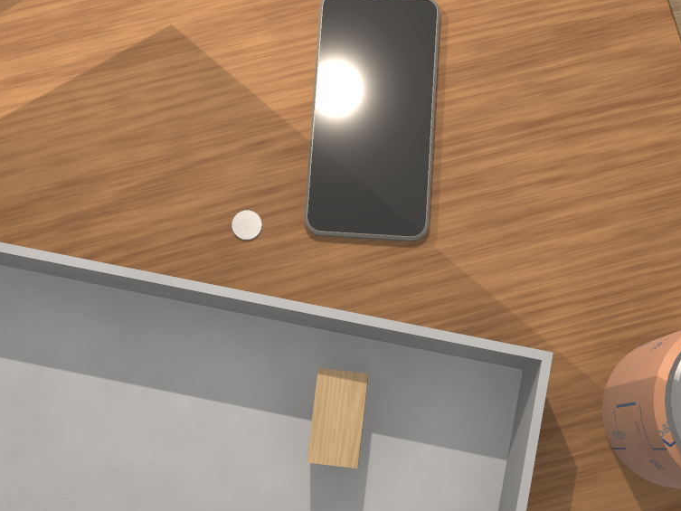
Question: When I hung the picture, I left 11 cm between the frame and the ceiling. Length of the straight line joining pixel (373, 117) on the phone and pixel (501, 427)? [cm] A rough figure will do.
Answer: 20

